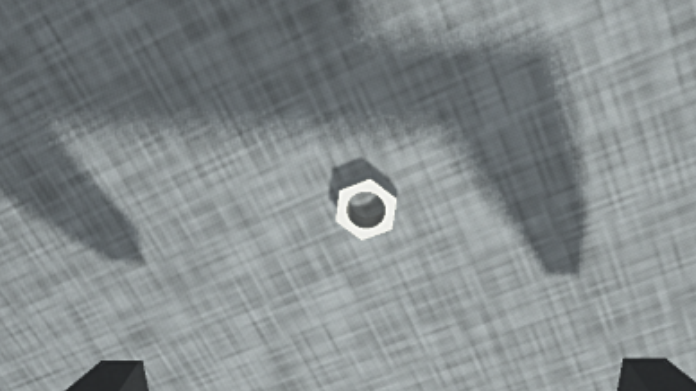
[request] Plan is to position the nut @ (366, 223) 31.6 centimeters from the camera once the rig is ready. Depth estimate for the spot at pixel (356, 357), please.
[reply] 15.3 centimeters.
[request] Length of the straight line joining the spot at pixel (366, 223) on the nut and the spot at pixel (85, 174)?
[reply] 6.8 centimeters.
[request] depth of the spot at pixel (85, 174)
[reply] 14.3 centimeters.
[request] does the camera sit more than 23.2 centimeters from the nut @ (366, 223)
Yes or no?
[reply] No.
